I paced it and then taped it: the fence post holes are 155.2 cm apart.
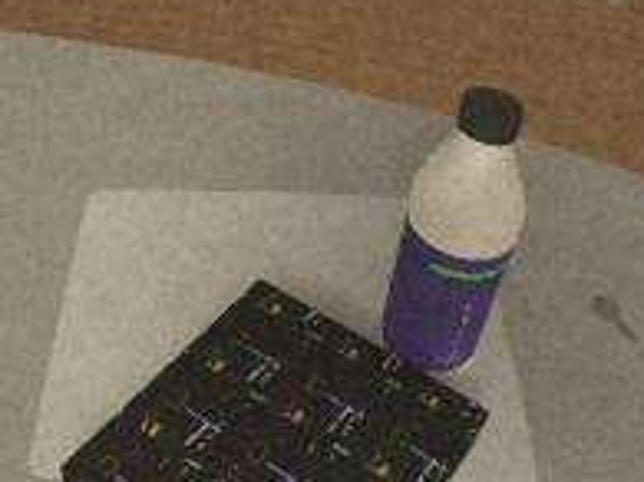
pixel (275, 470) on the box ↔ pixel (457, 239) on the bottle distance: 14.3 cm
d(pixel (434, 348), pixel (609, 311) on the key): 16.1 cm
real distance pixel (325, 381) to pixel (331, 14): 257.7 cm
